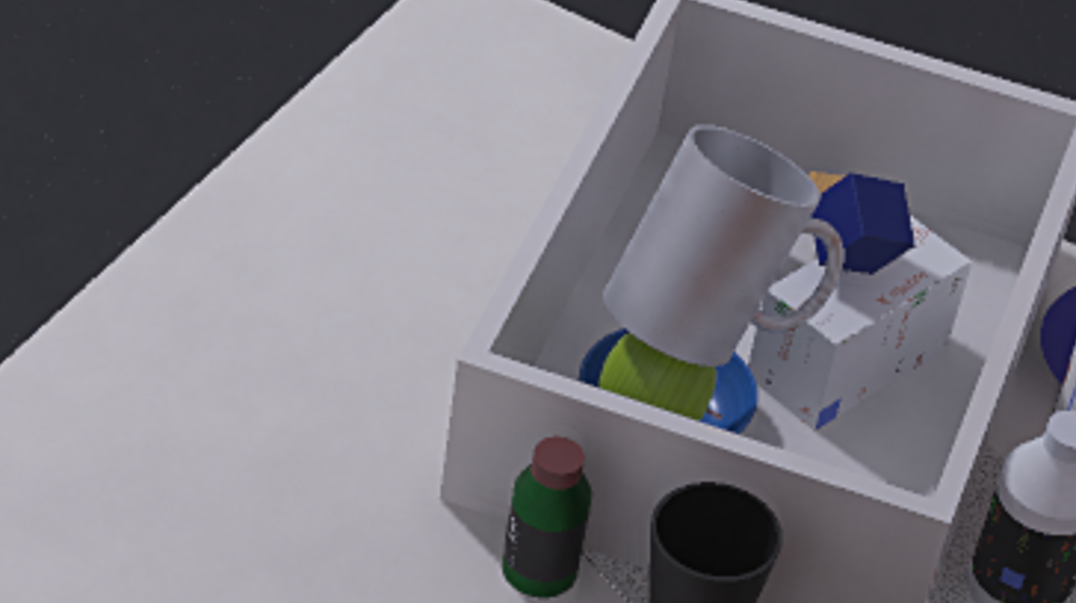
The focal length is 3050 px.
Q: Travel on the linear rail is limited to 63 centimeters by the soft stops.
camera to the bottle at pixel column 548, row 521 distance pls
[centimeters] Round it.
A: It's about 178 centimeters away.
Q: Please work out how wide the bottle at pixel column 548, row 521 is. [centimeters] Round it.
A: Approximately 4 centimeters.
